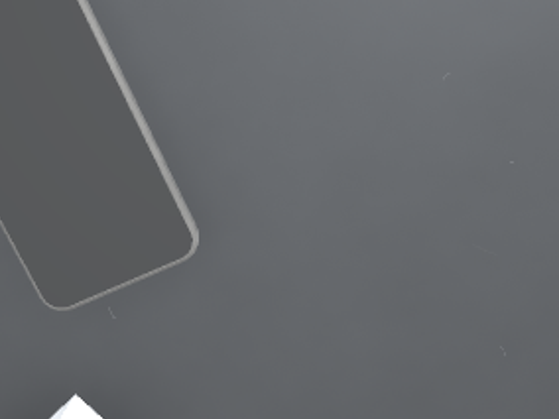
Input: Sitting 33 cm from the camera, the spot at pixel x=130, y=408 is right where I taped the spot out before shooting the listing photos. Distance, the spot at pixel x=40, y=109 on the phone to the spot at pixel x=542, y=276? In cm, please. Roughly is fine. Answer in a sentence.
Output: Taking depth into account, the spot at pixel x=40, y=109 on the phone and the spot at pixel x=542, y=276 are 22 cm apart.
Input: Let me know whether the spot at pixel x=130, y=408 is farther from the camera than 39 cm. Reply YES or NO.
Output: NO.
